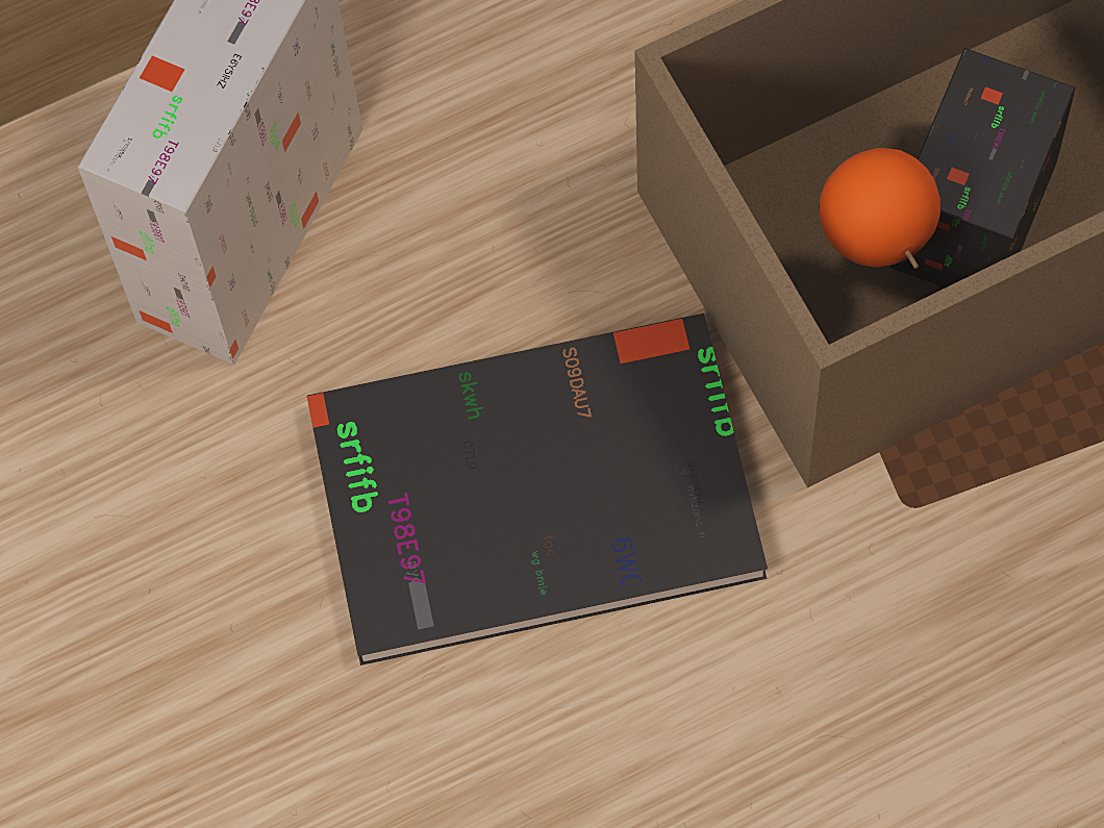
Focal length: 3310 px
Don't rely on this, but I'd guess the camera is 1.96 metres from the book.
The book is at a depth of 1.77 metres.
